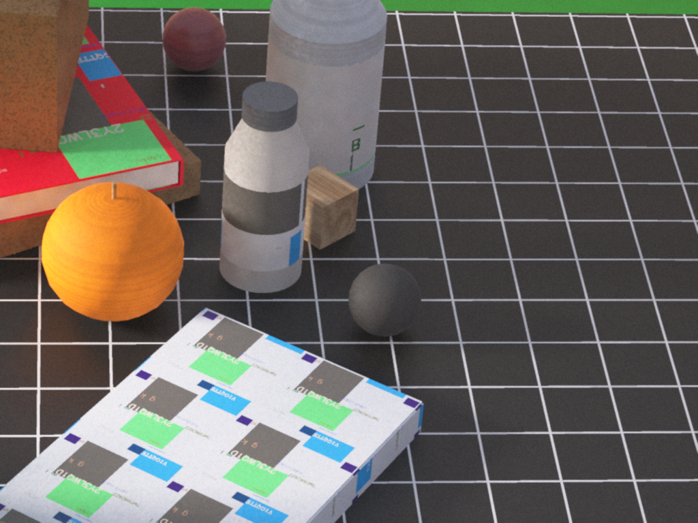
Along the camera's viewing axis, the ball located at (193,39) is 1.63 m out.
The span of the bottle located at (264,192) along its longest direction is 0.12 m.
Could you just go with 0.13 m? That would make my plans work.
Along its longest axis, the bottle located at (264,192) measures 0.12 m.
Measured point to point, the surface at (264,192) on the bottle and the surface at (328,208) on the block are 0.07 m apart.
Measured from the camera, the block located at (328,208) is 1.5 m away.
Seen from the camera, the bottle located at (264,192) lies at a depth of 1.44 m.
